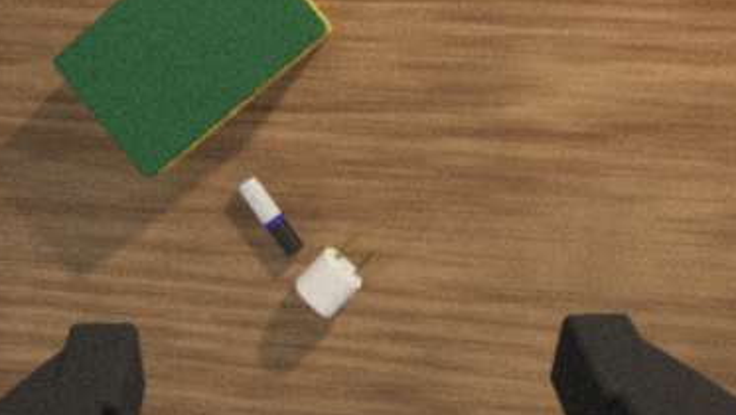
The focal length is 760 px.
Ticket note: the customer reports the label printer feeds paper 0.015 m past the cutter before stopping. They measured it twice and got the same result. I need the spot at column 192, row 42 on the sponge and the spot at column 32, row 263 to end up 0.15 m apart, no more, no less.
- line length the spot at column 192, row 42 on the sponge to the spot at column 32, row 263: 0.16 m.
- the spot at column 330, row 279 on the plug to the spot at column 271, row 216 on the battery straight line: 0.044 m.
